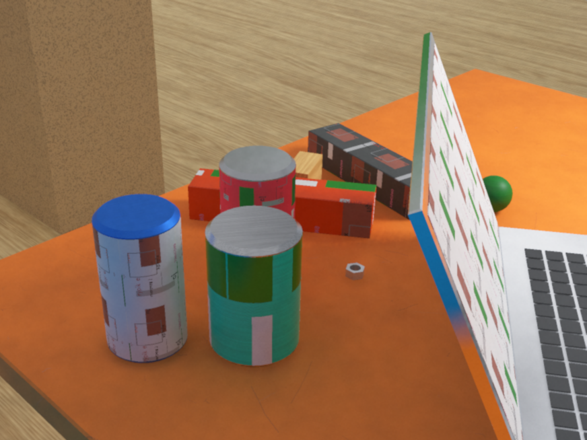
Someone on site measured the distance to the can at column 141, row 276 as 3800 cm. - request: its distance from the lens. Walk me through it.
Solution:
3800 cm can't be right, so I'll go by the picture.
Physical size ≈ 6.4 cm
Edges: (99, 282), (183, 274)
Size in the image = √((183 - 99)² + (282 - 274)²) = 84 px
Focal length ≈ 770 px
Depth = focal length · physical size / size in the image = 770 · 6.4 / 84 = 58.7 cm
